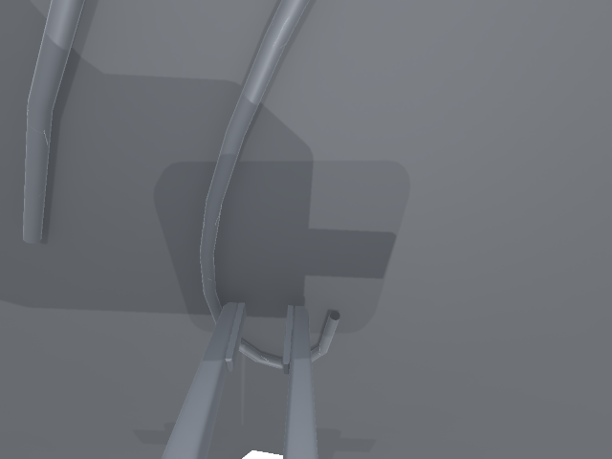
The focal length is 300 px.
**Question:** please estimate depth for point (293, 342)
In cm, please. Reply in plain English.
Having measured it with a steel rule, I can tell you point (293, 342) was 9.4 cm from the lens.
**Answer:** The depth is 9.4 cm.

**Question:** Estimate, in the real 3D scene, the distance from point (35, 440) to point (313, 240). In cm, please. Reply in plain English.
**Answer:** It comes to 27.7 cm.

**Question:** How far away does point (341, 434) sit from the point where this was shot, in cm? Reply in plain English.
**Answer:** 19.8 cm.

